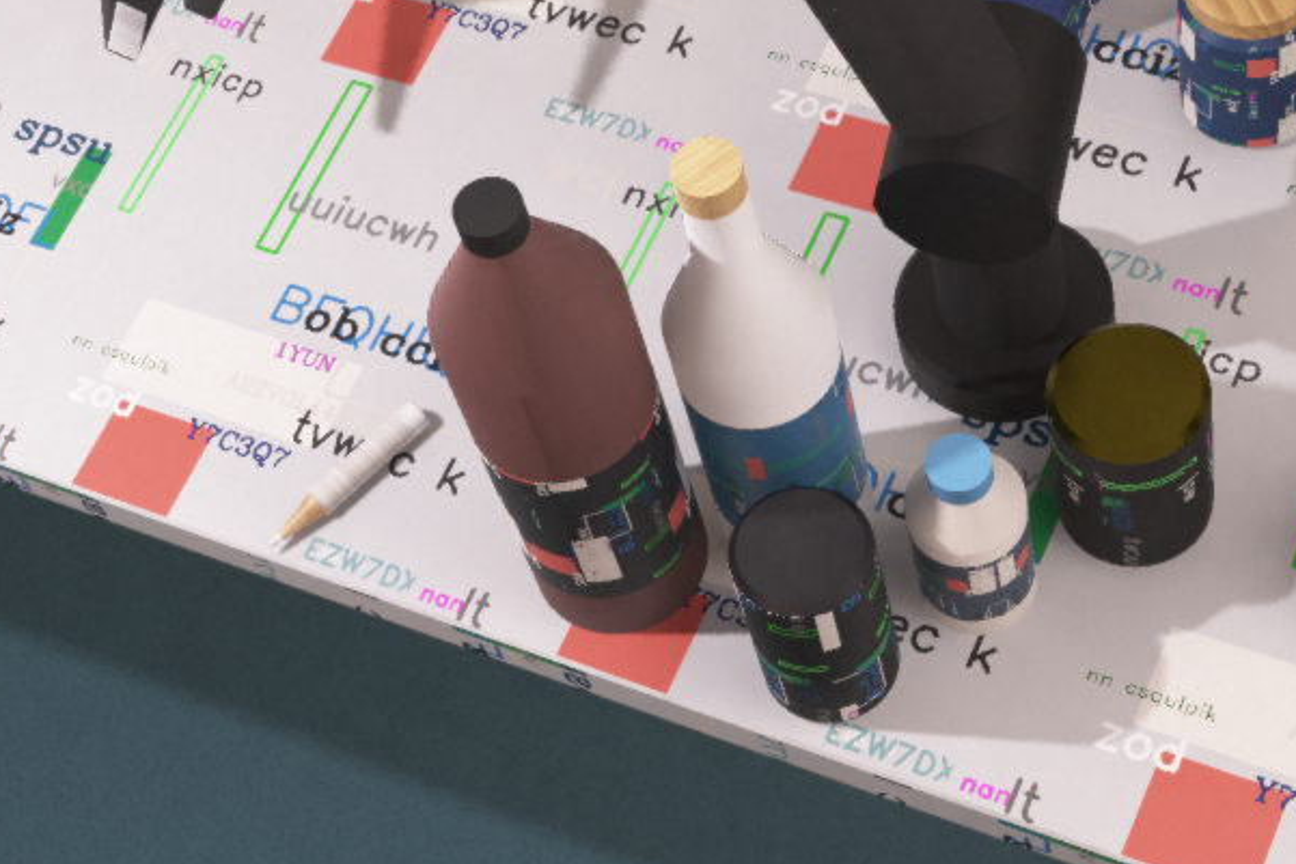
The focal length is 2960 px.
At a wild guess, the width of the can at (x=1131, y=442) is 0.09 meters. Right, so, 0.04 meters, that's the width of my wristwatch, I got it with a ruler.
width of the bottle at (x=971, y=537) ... 0.05 meters.
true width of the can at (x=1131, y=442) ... 0.07 meters.
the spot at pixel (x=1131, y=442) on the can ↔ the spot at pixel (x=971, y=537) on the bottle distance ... 0.08 meters.
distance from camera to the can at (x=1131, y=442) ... 1.32 meters.
